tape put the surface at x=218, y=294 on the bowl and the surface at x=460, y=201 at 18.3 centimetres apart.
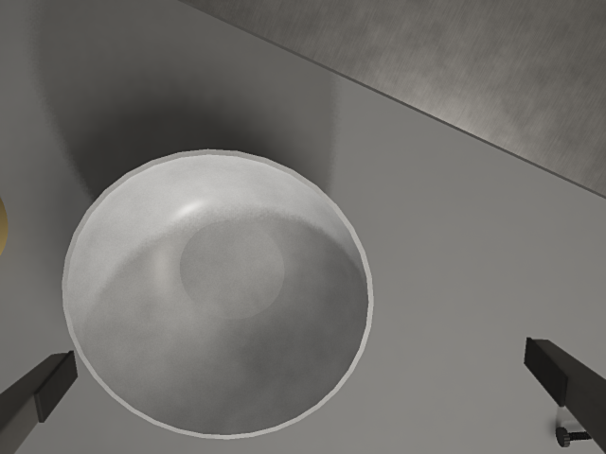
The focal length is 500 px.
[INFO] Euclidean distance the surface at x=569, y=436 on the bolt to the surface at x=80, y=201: 40.2 centimetres
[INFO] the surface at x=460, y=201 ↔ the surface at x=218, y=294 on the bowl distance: 18.3 centimetres
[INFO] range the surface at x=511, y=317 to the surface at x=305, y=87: 22.4 centimetres
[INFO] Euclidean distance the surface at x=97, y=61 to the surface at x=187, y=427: 24.3 centimetres
